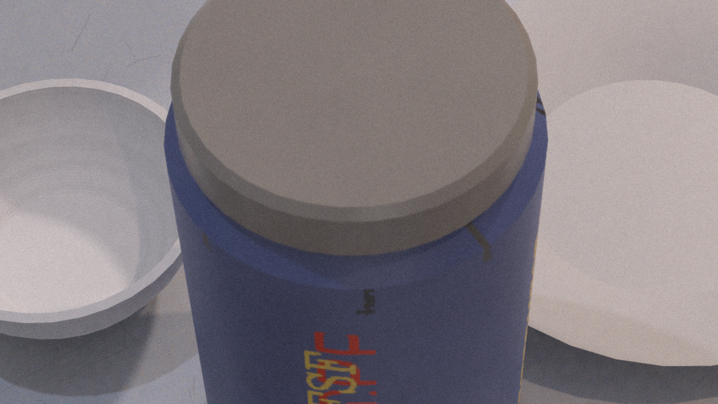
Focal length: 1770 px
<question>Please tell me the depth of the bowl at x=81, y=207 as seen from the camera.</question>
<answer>About 510 mm</answer>
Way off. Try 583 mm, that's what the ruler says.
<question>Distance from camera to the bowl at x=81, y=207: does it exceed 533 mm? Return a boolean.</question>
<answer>True</answer>
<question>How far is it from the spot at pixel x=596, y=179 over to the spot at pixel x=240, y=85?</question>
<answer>About 215 mm</answer>
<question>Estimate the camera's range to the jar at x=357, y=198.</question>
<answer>About 380 mm</answer>
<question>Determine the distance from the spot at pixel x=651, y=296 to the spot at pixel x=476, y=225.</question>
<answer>About 174 mm</answer>
